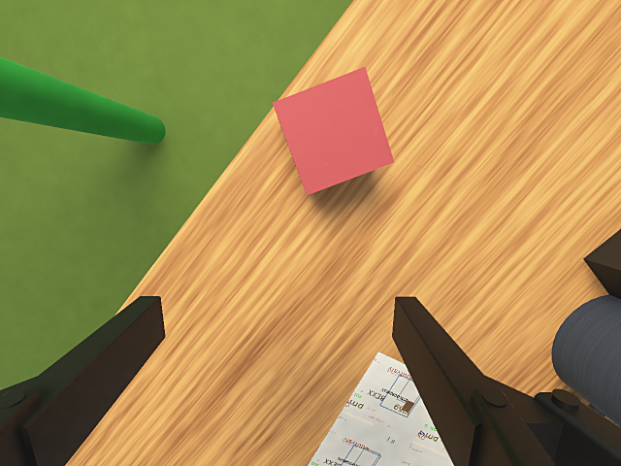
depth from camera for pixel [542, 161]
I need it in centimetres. 22.1cm
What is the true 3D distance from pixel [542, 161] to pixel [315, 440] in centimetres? 28.5cm
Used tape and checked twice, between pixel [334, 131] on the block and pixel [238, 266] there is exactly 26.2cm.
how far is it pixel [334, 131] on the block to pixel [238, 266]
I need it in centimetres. 26.2cm
